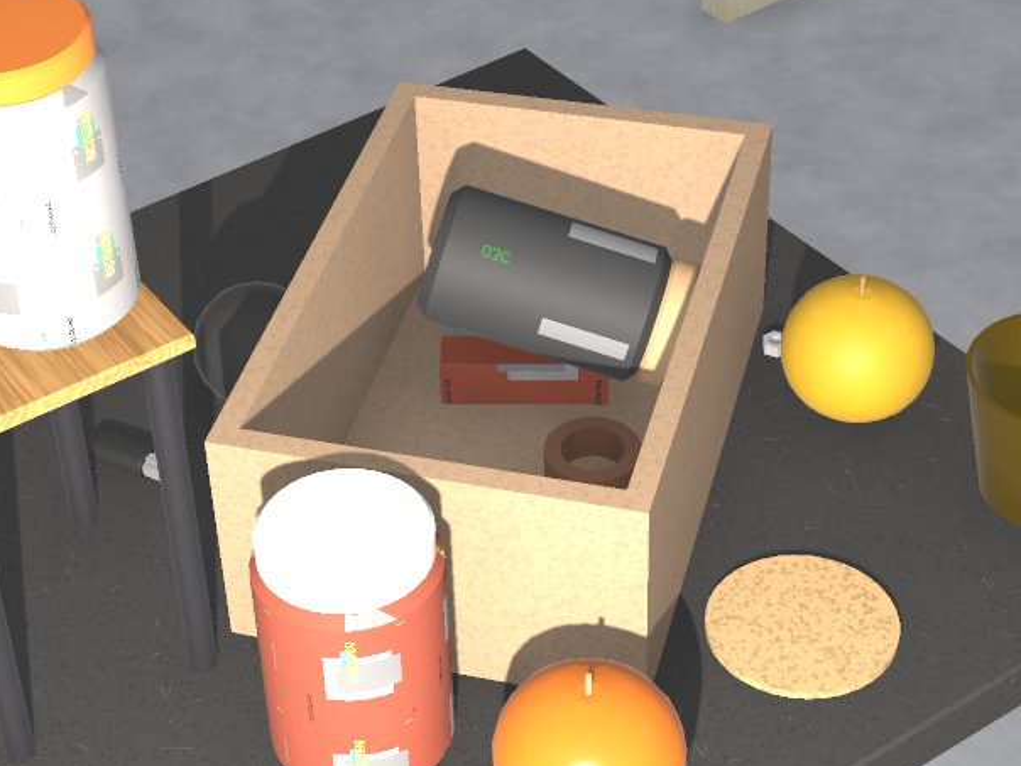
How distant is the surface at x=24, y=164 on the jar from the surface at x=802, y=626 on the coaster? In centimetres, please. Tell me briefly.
Approximately 43.1 centimetres.
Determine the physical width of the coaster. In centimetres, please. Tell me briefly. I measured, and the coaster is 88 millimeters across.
8.8 centimetres wide.
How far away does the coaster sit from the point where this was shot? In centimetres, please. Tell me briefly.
109.4 centimetres.
